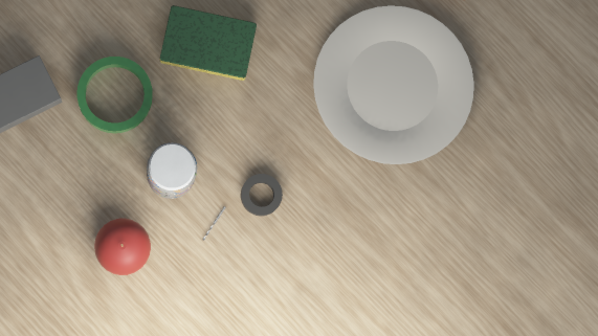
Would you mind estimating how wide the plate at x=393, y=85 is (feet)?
Around 0.7 feet
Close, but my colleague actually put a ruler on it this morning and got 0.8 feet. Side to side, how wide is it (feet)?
0.8 feet
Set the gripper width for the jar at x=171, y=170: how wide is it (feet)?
Around 0.2 feet
